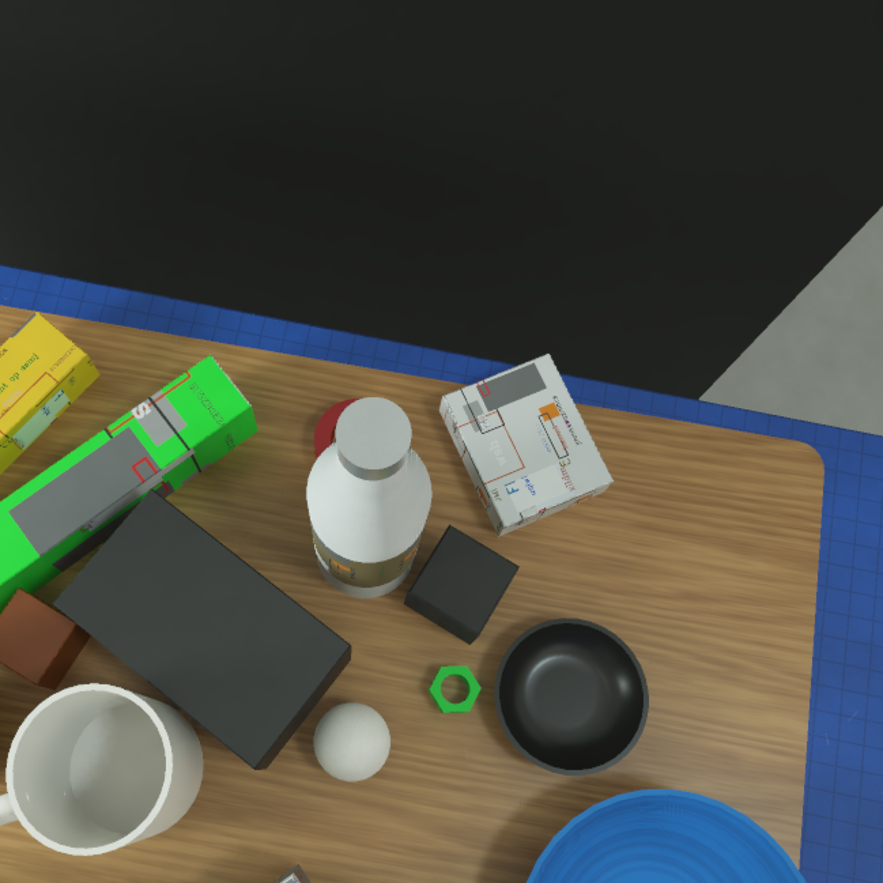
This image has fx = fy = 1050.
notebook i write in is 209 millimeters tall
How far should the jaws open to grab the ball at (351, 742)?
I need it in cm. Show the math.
Depth ≈ 57.3 cm
Edges: (314, 741), (389, 741)
Apparent size = 389 − 314 = 75 px
True size = depth × apparent size ÷ focal length = 57.3 × 75 ÷ 1050 = 4.1 cm
